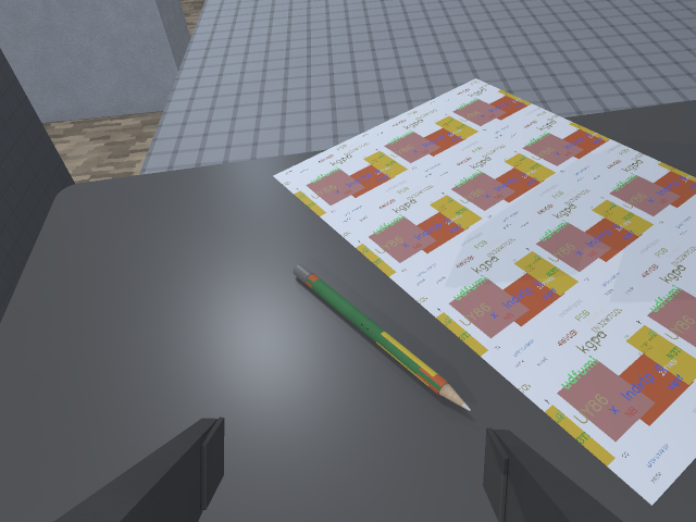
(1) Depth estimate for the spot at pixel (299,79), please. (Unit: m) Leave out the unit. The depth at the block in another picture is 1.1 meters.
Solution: 0.49
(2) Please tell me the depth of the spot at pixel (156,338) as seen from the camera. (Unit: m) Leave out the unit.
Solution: 0.29
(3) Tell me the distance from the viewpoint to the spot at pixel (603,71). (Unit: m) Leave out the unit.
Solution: 0.46
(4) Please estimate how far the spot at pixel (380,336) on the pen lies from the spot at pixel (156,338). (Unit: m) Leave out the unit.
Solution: 0.12
